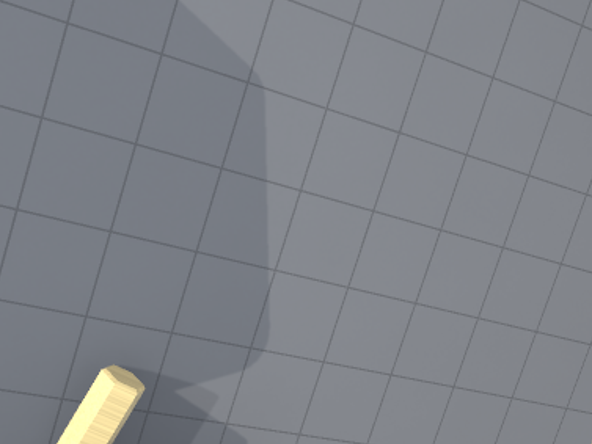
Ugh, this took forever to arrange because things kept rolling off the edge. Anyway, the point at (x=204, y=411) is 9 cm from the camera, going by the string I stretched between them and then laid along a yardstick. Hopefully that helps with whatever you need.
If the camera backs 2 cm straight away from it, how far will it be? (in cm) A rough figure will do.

It works out to 11 cm.

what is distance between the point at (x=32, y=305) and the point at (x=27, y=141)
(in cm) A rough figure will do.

2 cm

